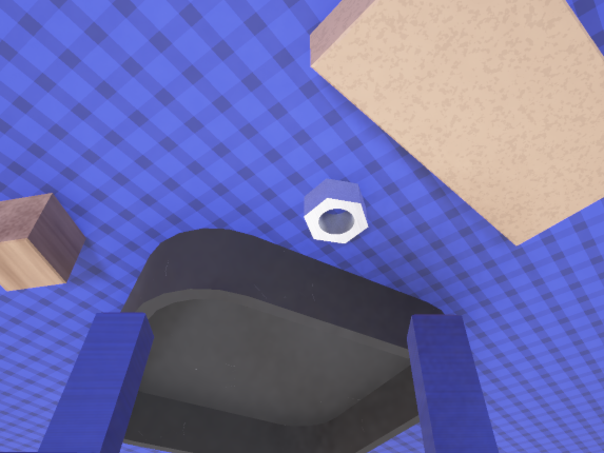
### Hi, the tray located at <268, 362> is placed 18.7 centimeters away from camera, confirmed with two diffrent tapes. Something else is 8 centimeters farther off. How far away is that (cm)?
It works out to 26.7 centimeters.

